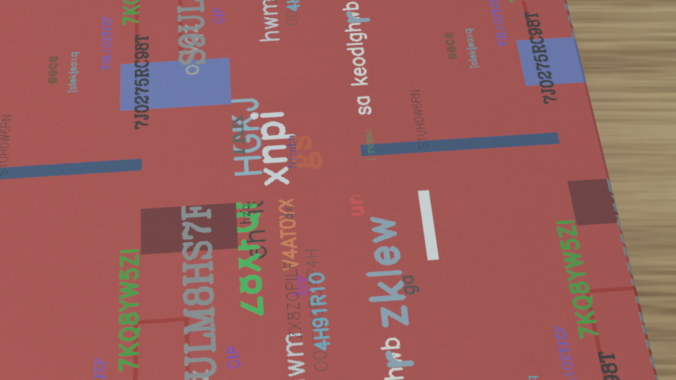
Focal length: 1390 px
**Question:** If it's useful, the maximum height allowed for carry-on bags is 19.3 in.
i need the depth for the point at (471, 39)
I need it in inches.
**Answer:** 14.1 in

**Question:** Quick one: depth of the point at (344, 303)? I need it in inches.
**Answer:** 12.3 in

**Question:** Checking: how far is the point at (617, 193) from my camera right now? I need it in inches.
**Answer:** 15.7 in

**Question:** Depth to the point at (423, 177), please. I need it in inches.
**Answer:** 13.1 in

